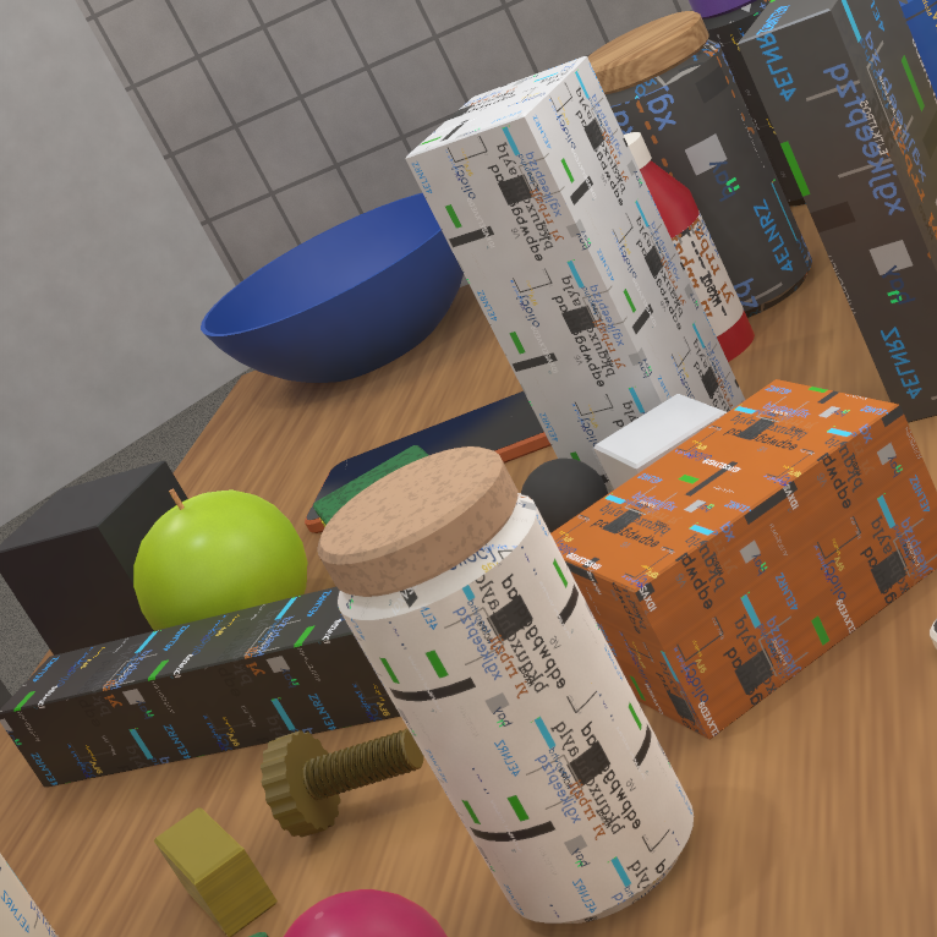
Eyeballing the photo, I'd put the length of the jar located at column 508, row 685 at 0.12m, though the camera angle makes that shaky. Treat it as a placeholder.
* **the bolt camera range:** 0.71m.
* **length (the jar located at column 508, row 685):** 0.15m.
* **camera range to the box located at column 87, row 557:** 0.94m.
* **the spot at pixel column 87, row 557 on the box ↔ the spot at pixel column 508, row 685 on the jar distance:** 0.45m.
